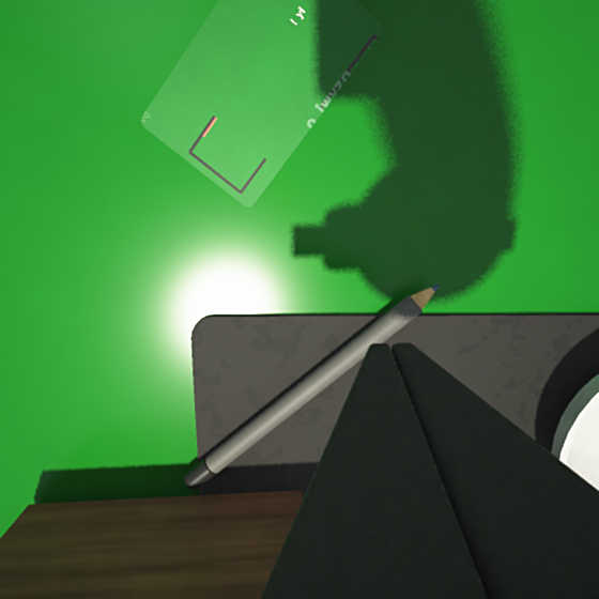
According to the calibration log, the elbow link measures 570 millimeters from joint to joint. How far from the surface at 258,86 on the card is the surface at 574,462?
222 millimeters
